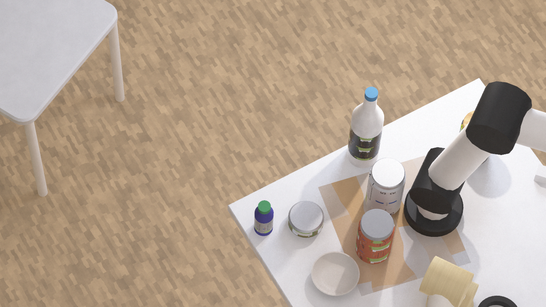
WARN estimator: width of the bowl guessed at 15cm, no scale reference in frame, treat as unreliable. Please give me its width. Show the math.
Depth ≈ 411.3 cm
Endpoints: (311, 273), (359, 273)
Size in the image = 359 - 311 = 48 px
Focal length ≈ 1760 px
Real size = depth * size in the image / focal length = 411.3 * 48 / 1760 = 11.2 cm
